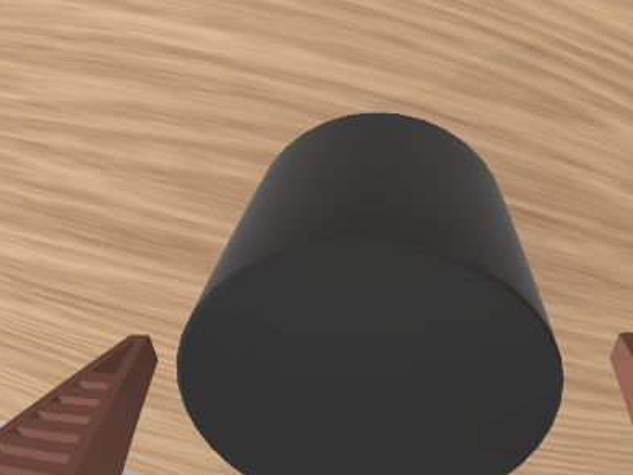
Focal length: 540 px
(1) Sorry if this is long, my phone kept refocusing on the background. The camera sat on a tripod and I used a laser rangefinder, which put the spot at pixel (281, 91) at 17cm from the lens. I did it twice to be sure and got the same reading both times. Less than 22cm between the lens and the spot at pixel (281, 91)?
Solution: Yes.
